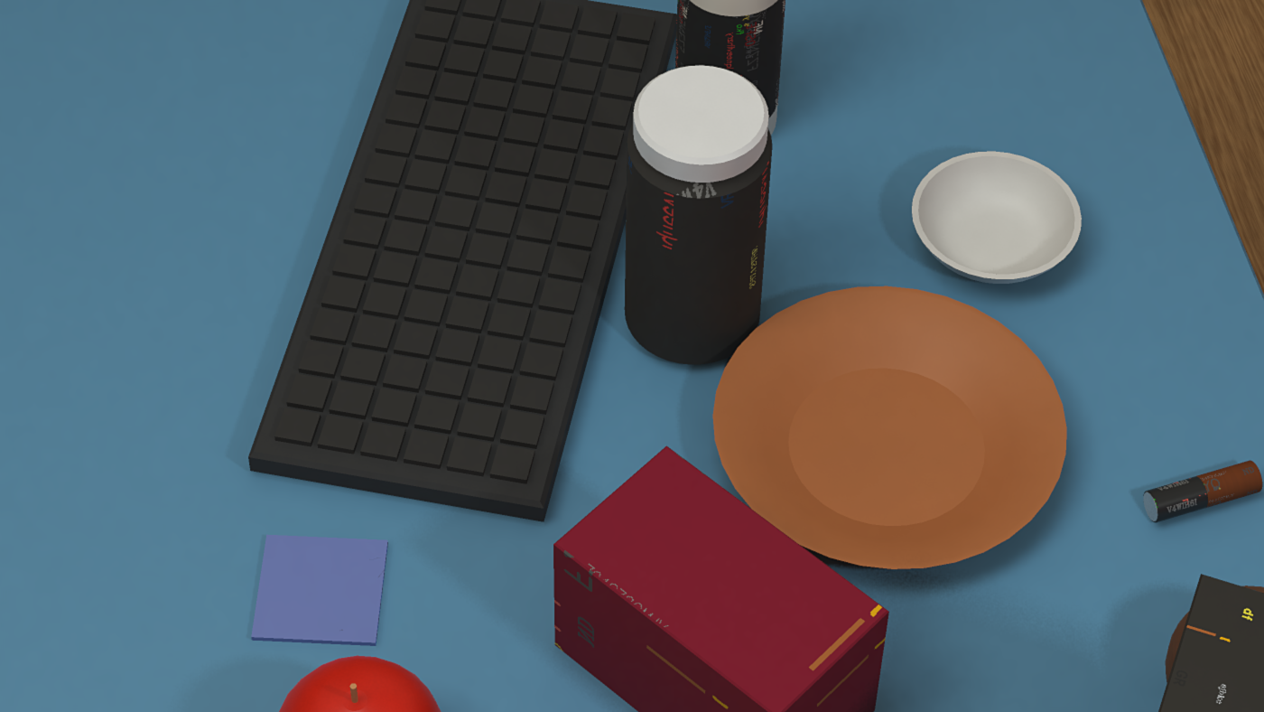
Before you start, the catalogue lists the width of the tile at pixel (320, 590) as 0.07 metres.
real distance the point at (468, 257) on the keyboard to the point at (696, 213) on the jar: 0.2 metres.
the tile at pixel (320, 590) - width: 0.07 metres.
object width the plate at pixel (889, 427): 0.21 metres.
